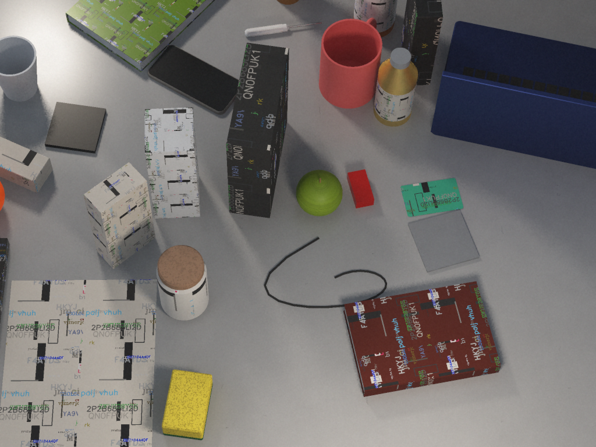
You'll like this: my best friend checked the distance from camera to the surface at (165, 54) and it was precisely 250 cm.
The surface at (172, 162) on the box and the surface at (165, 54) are 39 cm apart.
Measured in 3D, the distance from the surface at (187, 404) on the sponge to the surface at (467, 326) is 48 cm.
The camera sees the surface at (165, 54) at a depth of 250 cm.
